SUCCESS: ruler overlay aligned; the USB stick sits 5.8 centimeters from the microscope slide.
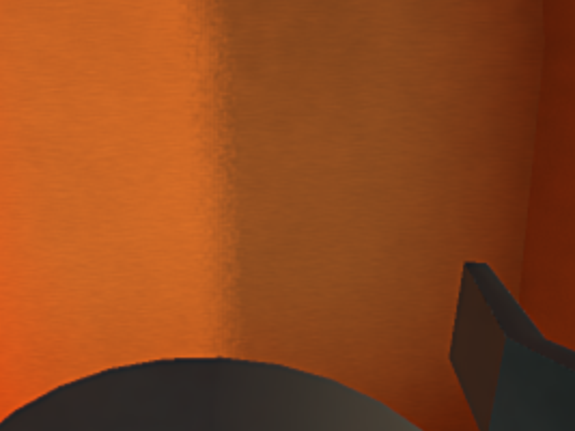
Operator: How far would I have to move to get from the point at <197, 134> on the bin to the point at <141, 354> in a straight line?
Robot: 10 centimeters.
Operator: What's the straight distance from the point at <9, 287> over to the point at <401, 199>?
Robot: 16 centimeters.
